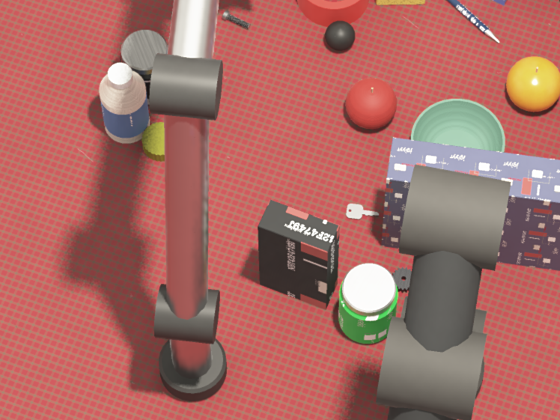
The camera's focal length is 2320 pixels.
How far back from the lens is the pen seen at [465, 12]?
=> The camera is 3.04 metres from the pen seen at [465, 12].
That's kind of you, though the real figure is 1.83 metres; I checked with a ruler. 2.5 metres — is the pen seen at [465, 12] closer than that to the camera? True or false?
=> true
